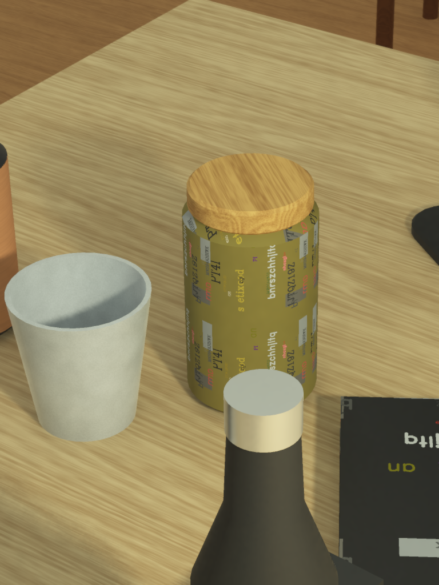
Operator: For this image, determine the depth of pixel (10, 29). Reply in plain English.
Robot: Roughly 3053 millimetres from the viewpoint.
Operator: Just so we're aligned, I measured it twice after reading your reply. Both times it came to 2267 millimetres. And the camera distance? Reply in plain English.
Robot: Using the given value, 2267 millimetres.
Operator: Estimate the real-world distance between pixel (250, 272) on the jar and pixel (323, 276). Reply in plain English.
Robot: Straight line: 149 millimetres.
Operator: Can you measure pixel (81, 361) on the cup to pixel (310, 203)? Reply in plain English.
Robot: 116 millimetres
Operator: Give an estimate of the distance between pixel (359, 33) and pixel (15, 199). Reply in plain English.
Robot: Straight line: 1381 millimetres.
